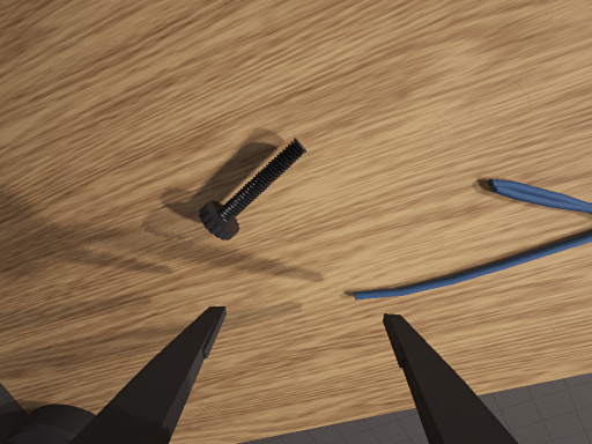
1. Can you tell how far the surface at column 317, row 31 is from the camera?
13.6 centimetres
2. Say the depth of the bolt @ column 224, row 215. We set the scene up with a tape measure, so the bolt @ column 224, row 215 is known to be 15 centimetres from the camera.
15 centimetres
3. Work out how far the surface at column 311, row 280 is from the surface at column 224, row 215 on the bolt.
6.9 centimetres
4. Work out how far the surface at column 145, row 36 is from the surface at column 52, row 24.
4.8 centimetres
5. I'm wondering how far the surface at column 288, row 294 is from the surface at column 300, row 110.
11.2 centimetres
